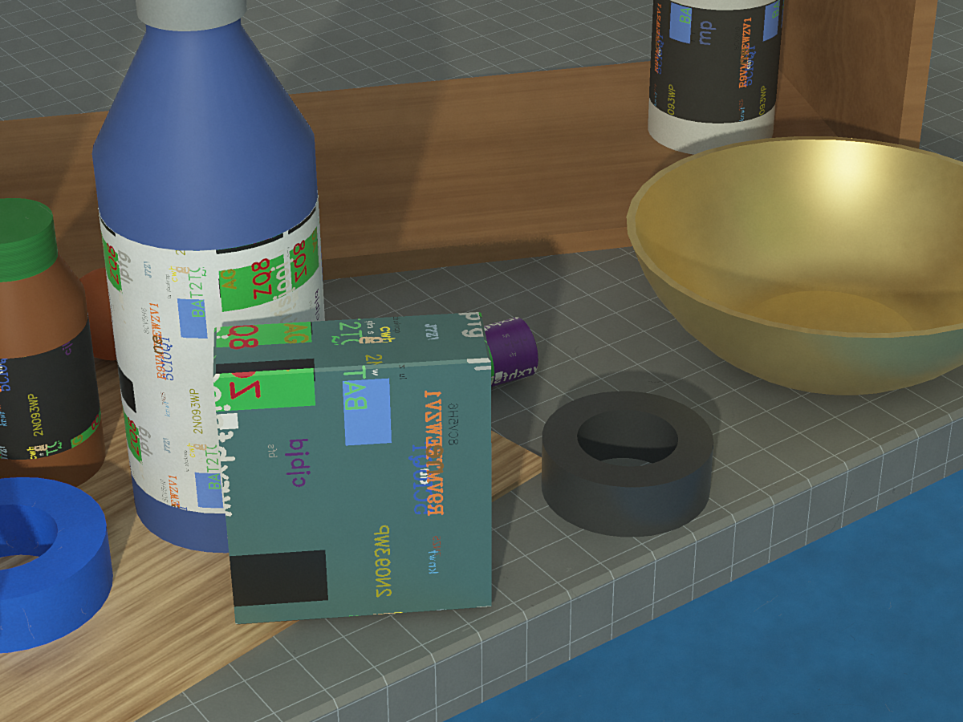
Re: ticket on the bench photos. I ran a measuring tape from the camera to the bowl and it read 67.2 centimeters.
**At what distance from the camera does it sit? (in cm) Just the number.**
67.2

